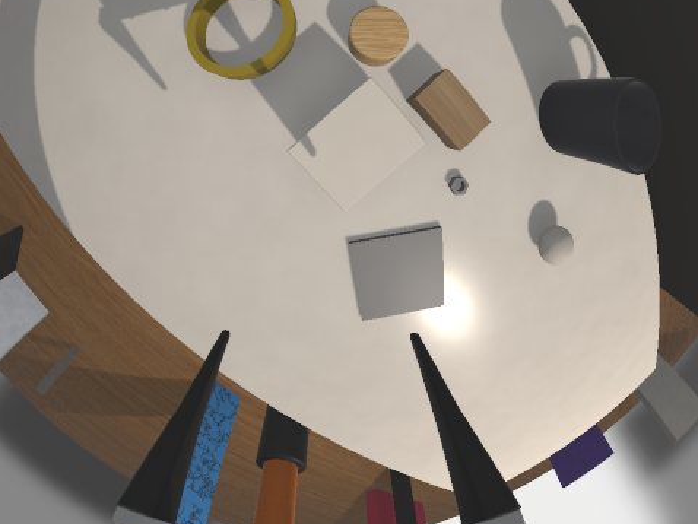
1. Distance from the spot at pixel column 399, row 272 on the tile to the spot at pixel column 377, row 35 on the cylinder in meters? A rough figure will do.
~0.21m
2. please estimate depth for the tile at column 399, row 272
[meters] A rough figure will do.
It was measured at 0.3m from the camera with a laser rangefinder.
0.3m
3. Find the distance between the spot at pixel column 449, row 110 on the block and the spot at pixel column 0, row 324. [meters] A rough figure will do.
~2.35m
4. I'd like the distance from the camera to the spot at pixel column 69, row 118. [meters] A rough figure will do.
~0.21m
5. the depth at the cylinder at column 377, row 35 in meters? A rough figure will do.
~0.18m
